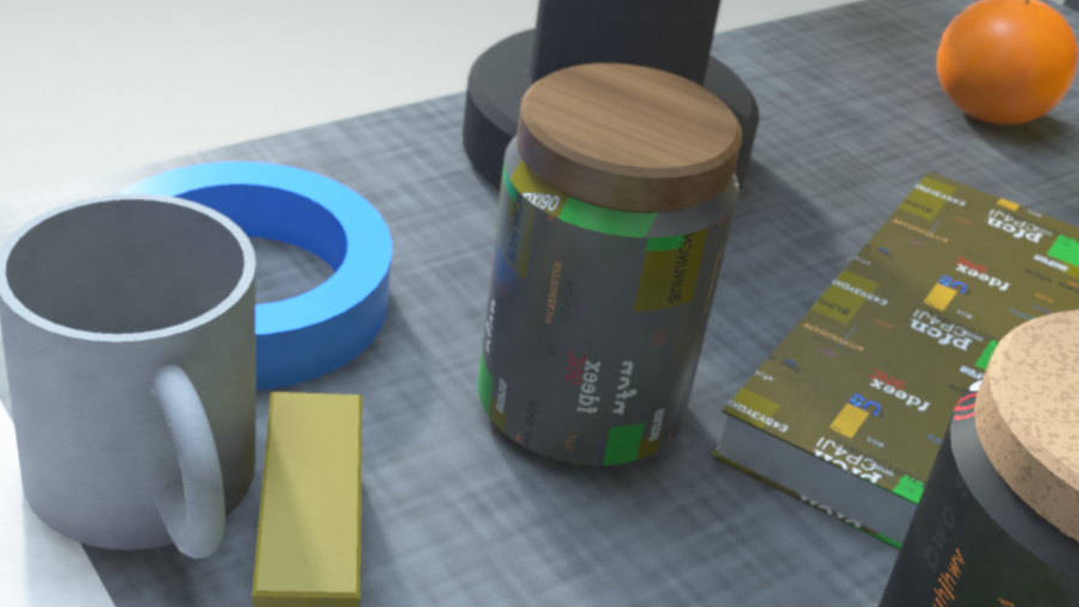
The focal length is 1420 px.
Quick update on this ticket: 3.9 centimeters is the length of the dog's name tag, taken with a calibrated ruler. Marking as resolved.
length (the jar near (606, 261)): 12.5 centimeters
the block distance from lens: 38 centimeters
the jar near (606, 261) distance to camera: 40.5 centimeters
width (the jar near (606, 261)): 6.8 centimeters
